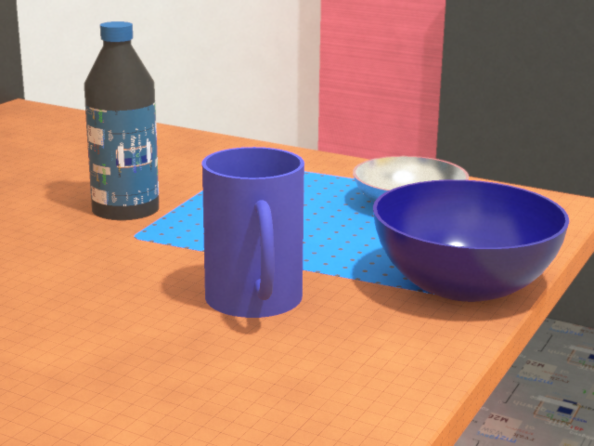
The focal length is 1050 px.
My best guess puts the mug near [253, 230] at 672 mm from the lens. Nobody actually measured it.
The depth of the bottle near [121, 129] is 977 mm.
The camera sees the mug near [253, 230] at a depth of 795 mm.
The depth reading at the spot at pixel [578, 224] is 1015 mm.
